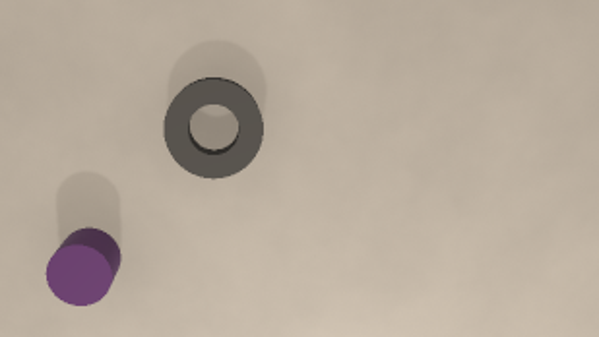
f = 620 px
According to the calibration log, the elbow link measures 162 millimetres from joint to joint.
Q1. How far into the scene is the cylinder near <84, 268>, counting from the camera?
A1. 382 millimetres

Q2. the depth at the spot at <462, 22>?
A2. 412 millimetres

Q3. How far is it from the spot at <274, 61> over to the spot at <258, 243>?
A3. 123 millimetres

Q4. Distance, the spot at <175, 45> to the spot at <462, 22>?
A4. 182 millimetres

